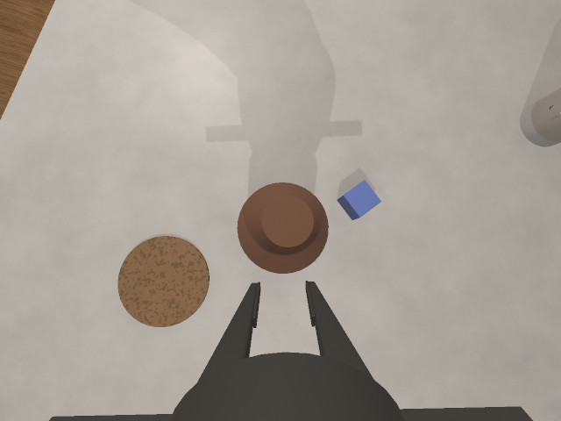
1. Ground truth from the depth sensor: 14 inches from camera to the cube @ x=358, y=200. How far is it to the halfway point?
7 inches
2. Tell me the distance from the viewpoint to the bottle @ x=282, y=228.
8 inches
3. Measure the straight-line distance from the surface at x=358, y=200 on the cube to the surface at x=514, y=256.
9 inches
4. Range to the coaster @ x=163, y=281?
14.1 inches
